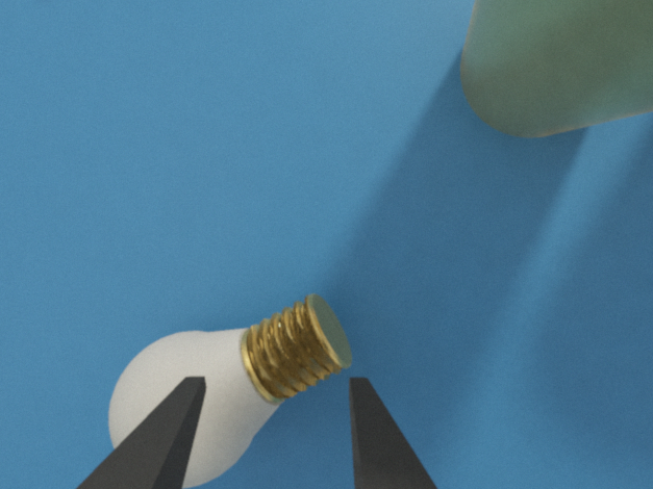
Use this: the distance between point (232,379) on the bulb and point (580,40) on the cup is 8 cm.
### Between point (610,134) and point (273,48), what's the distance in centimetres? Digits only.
8.5

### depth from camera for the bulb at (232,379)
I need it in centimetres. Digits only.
8.5

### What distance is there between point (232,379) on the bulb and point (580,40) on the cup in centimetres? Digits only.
8

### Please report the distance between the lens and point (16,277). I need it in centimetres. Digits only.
12.2

